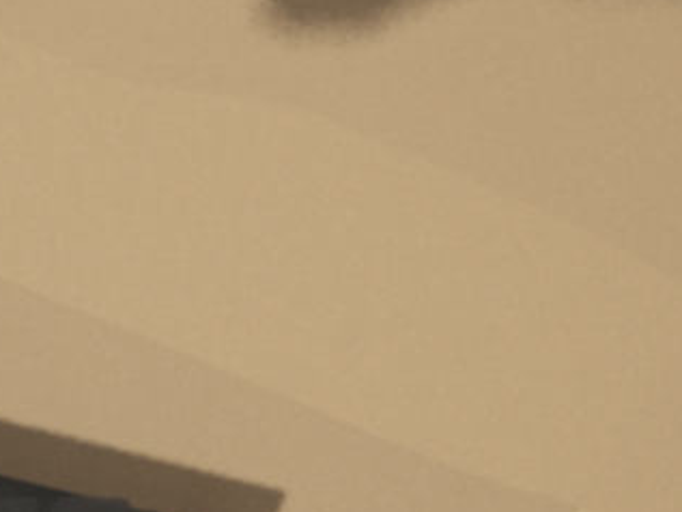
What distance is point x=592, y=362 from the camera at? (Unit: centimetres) 25.6
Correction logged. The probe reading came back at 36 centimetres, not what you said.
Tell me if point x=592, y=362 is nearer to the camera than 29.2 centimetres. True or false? false
